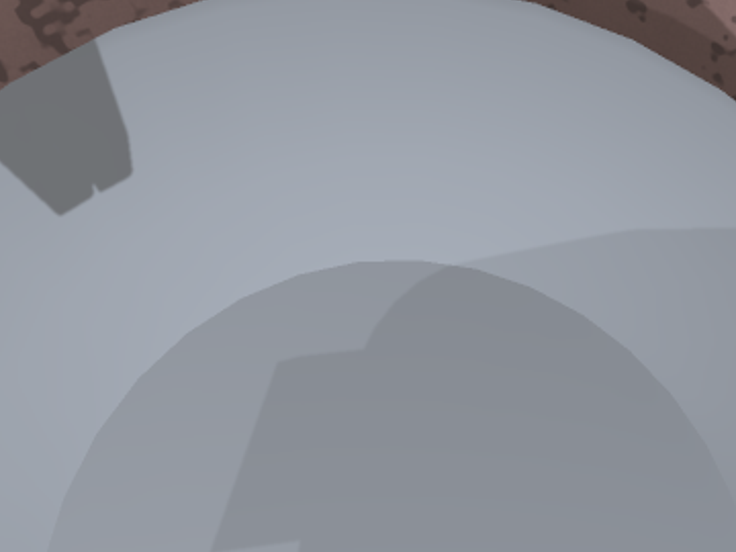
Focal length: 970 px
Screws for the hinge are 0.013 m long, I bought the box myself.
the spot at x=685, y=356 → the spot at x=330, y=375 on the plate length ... 0.071 m
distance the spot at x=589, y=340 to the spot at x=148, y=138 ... 0.093 m
